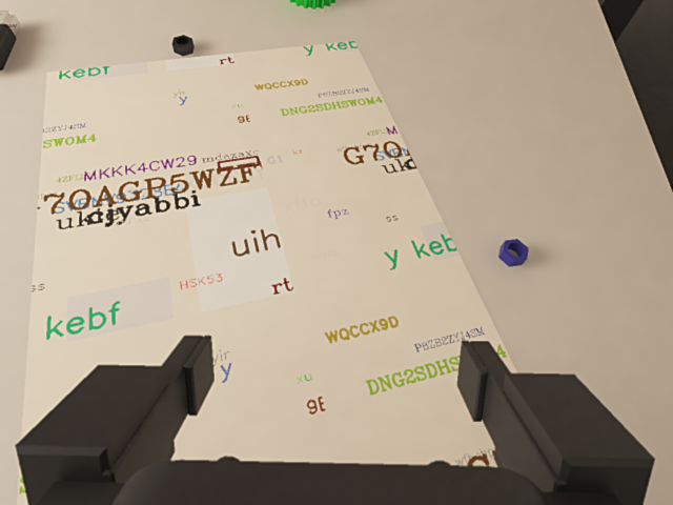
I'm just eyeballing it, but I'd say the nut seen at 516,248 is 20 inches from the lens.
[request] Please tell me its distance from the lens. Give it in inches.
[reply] around 9.2 inches
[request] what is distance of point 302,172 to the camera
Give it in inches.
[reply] around 10 inches
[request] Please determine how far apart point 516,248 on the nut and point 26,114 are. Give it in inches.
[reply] around 11.7 inches
